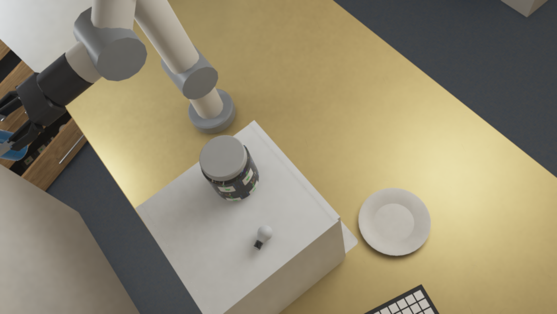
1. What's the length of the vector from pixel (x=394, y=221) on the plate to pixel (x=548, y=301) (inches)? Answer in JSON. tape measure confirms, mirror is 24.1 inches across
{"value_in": 13}
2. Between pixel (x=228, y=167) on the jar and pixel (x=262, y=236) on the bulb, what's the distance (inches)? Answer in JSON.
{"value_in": 5}
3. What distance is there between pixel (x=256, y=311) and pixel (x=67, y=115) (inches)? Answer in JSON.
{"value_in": 65.7}
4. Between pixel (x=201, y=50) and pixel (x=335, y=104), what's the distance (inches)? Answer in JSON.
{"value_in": 16.7}
